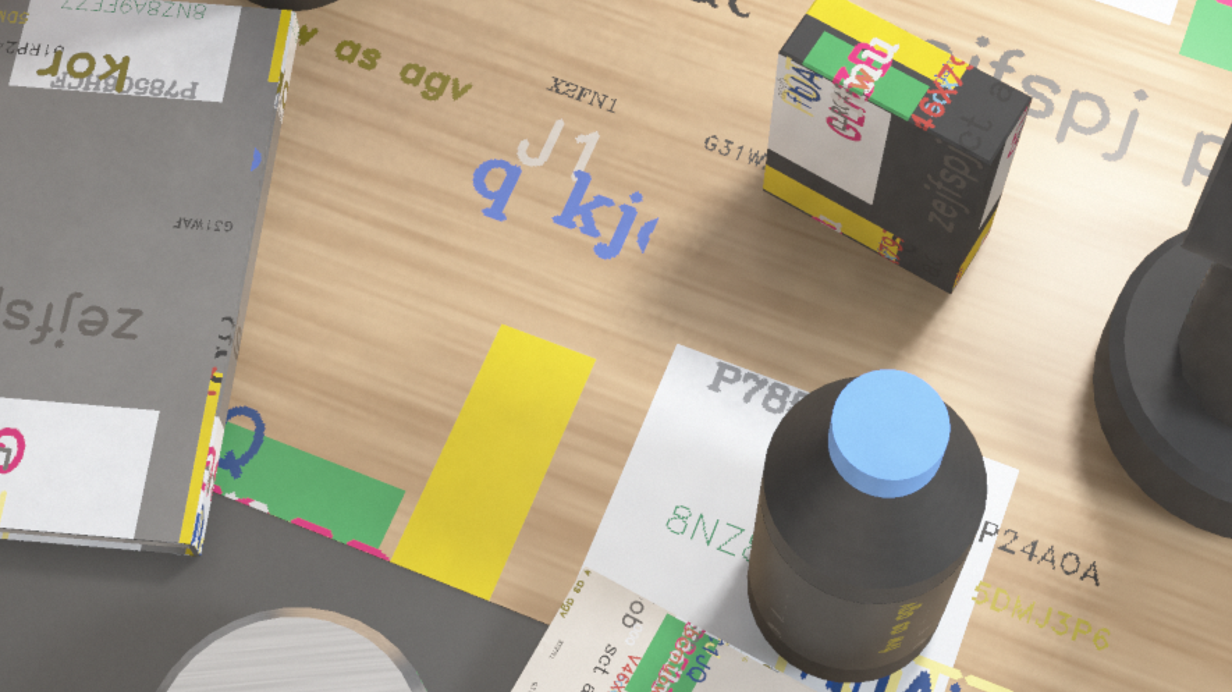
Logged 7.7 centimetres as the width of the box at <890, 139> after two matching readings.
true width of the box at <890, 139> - 7.7 centimetres.
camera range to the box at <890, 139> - 67.5 centimetres.
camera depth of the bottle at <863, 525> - 58.2 centimetres.
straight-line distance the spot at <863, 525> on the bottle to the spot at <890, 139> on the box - 13.8 centimetres.
